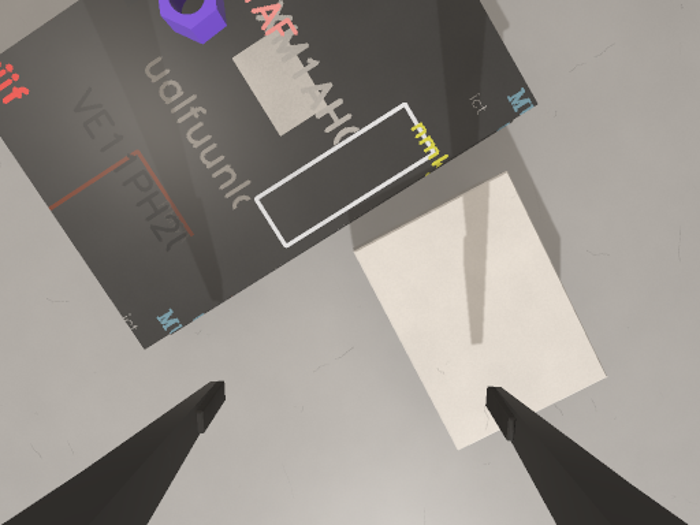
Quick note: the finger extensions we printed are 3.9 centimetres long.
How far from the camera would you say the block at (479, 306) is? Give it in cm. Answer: About 13.2 centimetres from the camera.
